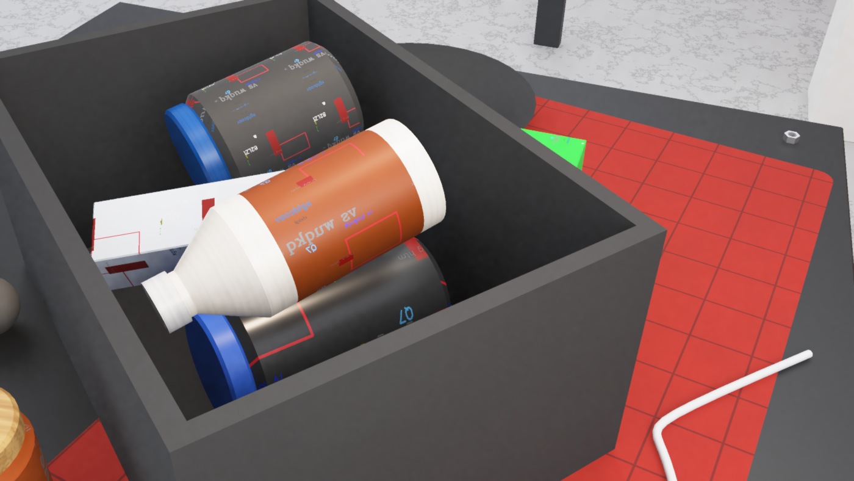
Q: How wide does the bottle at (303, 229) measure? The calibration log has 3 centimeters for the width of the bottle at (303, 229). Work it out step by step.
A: True span ≈ 3.0 cm (as stated)
No estimate is needed, so the answer is 3.0 cm.
